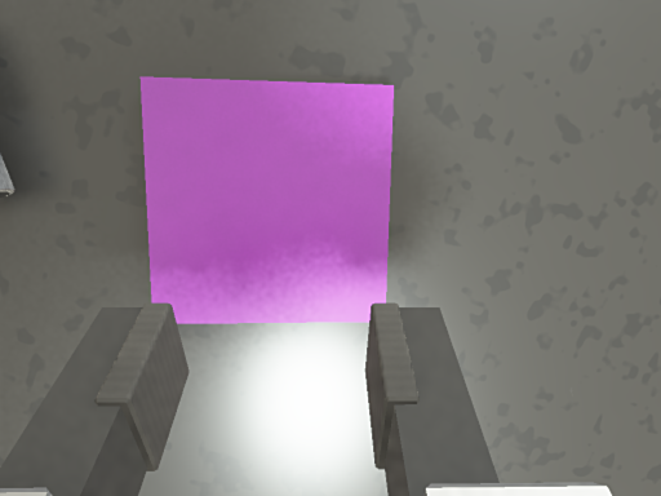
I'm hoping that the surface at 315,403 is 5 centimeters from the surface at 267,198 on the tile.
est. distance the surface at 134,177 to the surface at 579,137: 14 centimeters
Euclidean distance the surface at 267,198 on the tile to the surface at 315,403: 7 centimeters
